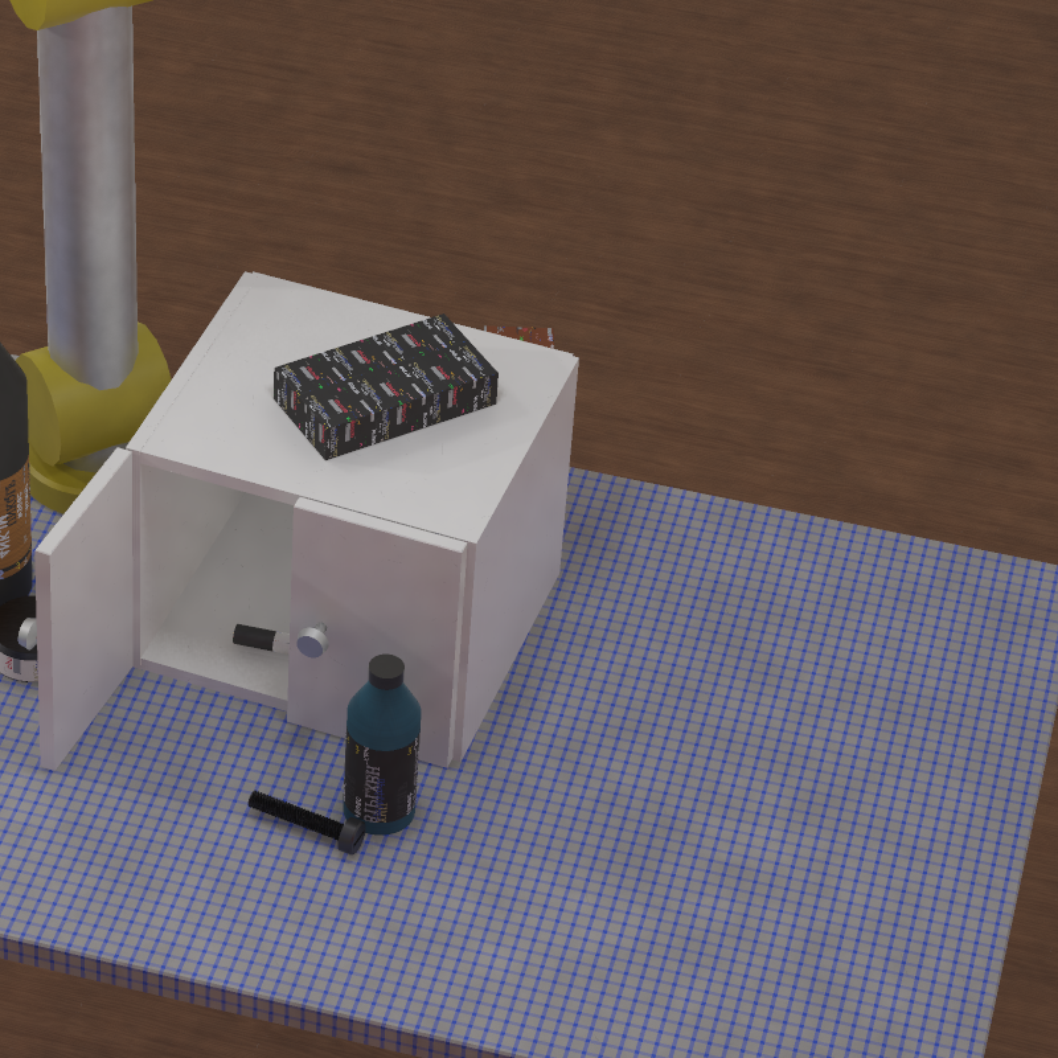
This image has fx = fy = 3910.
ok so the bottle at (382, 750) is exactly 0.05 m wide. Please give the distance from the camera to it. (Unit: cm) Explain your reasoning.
Physical span = 5.0 cm (as stated)
Edges: (345, 742), (418, 747)
Apparent span = √((418 - 345)² + (747 - 742)²) = 73 px
Distance = focal length · physical span / apparent span = 3910 · 5.0 / 73 = 267.8 cm
